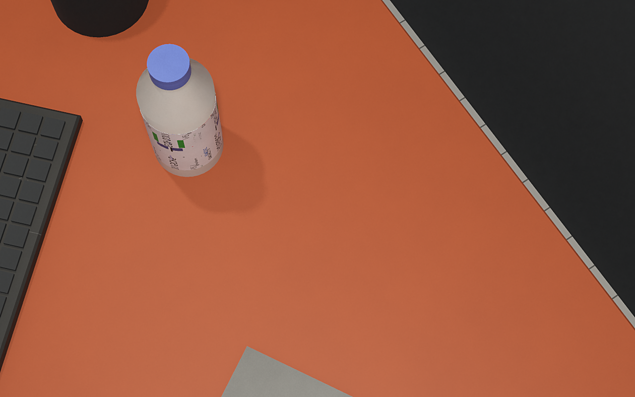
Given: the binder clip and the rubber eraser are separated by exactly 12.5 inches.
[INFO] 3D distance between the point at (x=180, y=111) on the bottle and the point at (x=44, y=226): 6.5 inches
